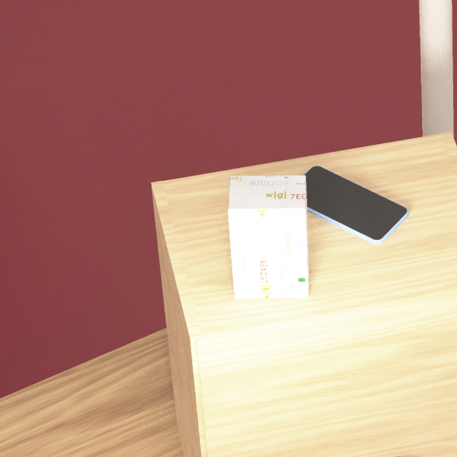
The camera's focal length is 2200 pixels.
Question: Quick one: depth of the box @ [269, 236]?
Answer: 2.74 meters

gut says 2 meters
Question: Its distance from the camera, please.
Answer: 2.74 meters

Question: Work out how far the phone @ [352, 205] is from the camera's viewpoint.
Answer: 2.93 meters

